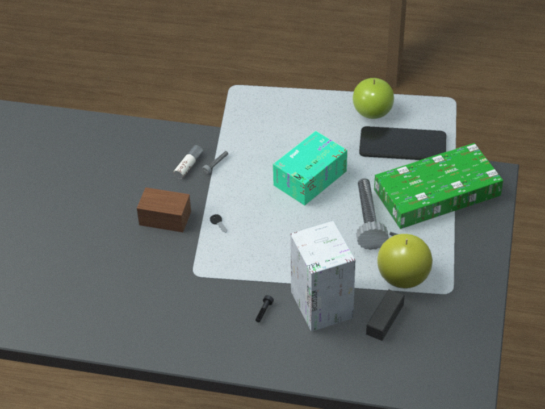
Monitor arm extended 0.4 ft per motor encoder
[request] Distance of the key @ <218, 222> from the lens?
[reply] 6.4 ft
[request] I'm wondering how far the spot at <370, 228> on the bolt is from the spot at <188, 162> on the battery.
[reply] 1.1 ft
